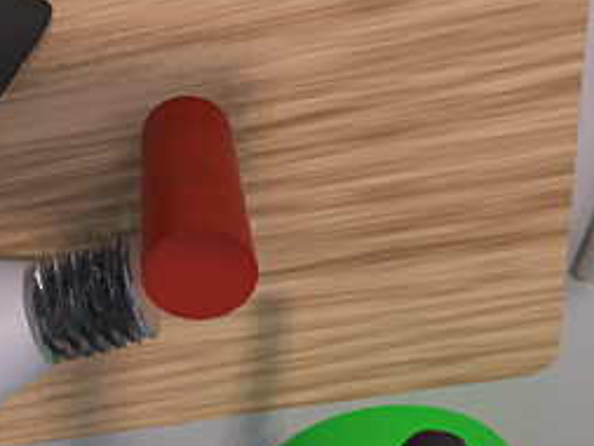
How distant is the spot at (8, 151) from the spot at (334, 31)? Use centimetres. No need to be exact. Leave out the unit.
8
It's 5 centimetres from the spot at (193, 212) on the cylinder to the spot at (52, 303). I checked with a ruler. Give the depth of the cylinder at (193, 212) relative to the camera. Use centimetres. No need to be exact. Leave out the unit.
14
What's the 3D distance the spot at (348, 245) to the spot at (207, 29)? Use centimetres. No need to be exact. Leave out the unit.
7
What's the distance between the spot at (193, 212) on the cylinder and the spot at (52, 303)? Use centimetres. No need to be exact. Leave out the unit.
5
